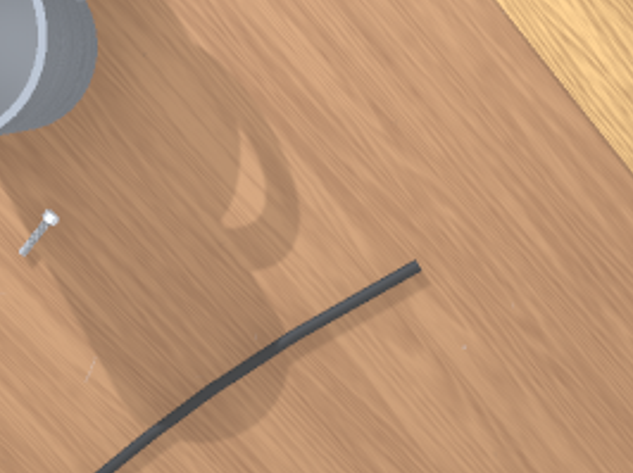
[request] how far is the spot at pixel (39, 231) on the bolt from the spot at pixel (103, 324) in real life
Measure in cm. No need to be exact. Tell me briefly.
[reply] Approximately 5 cm.
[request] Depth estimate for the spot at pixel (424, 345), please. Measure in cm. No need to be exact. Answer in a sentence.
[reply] The camera is 42 cm from the spot at pixel (424, 345).
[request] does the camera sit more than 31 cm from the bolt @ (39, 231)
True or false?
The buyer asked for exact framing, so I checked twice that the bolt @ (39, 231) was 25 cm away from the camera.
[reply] False.
